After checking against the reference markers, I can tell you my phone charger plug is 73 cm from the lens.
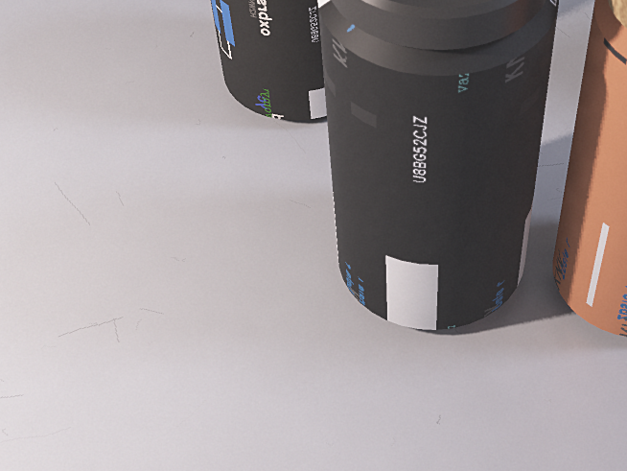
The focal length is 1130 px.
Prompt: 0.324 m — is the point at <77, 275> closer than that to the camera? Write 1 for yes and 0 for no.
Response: 0

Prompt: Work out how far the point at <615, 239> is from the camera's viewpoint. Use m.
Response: 0.365

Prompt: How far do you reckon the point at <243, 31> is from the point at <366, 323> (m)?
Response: 0.126

